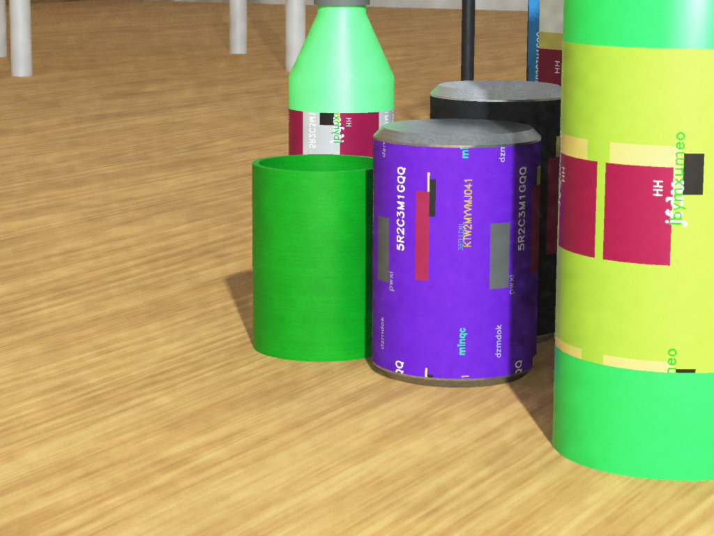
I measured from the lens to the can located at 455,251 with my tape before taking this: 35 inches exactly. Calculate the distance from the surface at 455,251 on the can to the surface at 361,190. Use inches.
3.3 inches

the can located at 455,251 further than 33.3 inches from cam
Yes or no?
yes

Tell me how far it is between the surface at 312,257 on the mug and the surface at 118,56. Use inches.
93.7 inches

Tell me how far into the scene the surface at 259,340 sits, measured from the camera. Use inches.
38.5 inches

